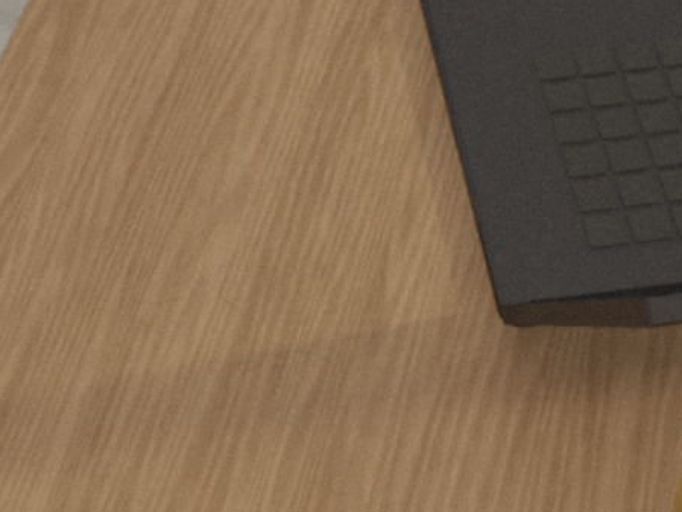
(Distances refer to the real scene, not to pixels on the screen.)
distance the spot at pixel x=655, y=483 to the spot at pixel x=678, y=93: 19.1cm
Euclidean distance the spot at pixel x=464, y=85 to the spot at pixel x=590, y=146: 6.4cm
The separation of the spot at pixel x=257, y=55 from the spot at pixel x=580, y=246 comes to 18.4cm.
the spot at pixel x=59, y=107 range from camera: 71.8cm
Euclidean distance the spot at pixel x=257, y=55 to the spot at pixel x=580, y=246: 18.4cm
